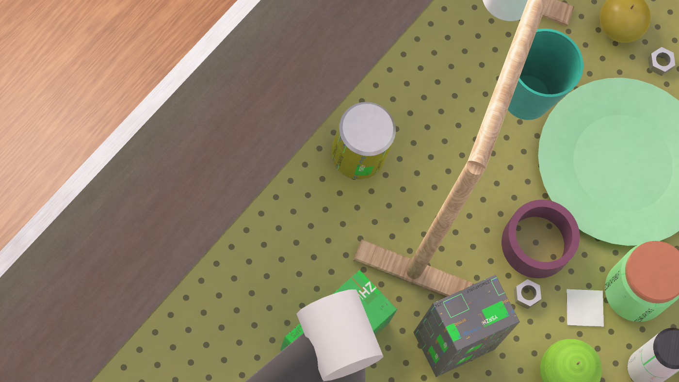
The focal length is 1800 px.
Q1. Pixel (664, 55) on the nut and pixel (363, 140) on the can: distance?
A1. 48 centimetres

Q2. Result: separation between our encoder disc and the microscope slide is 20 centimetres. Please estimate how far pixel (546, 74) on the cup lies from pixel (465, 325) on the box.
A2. 33 centimetres

